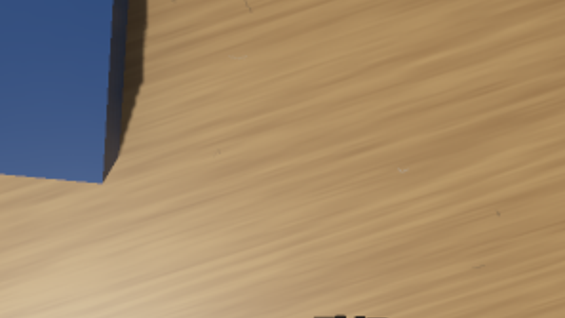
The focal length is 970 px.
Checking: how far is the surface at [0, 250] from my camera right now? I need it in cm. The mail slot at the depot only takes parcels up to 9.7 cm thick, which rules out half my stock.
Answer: In camera coordinates, the surface at [0, 250] has a depth of 18.1 cm.
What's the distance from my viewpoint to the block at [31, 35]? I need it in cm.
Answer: The scene depth at the block at [31, 35] is 15.3 cm.
